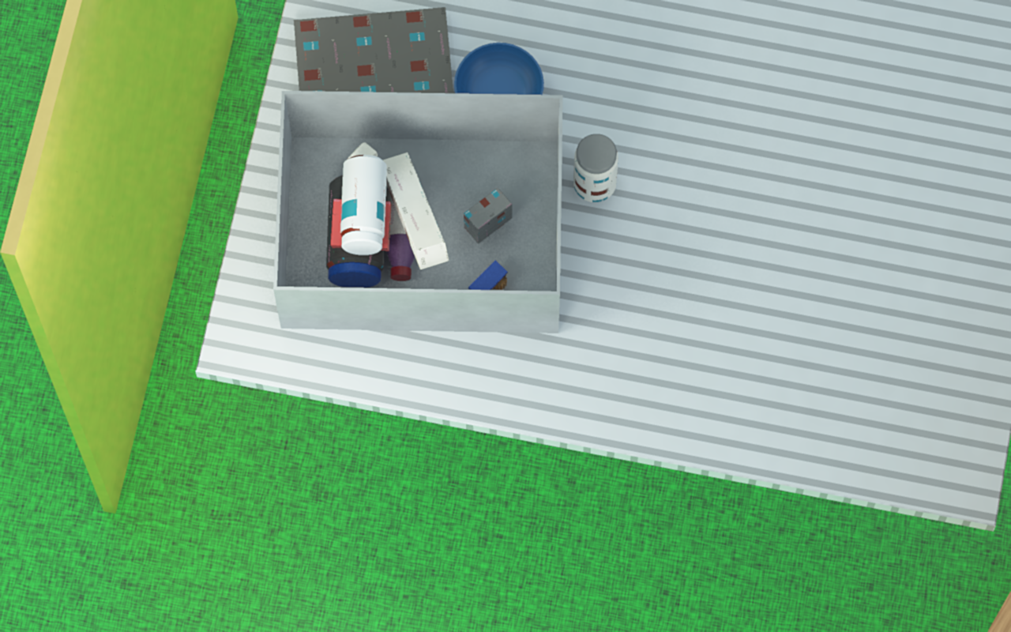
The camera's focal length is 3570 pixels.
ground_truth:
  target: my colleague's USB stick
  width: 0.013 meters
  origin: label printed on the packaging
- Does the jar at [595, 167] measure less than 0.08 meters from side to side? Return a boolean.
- True
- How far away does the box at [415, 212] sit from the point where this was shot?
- Roughly 5.05 meters
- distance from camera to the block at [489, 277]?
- Roughly 5.13 meters
